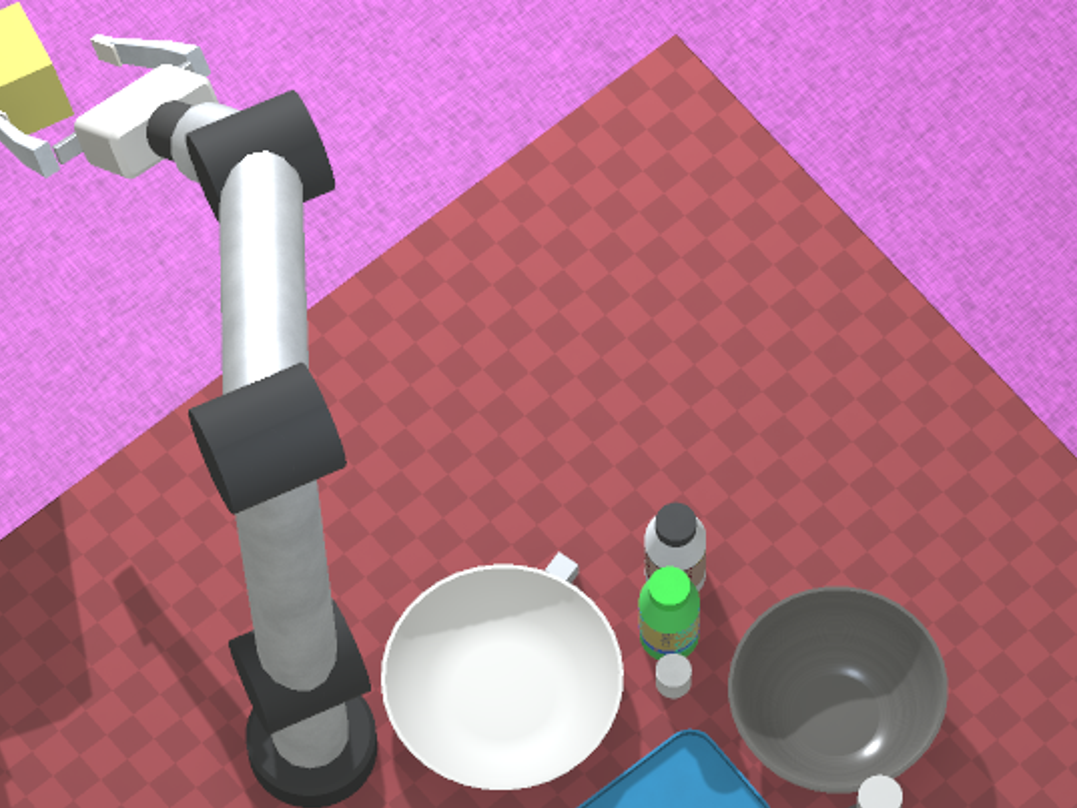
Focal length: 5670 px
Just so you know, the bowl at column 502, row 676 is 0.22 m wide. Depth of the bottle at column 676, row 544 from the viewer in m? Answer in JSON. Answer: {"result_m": 5.14}
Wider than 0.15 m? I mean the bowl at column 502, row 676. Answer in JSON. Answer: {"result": true}
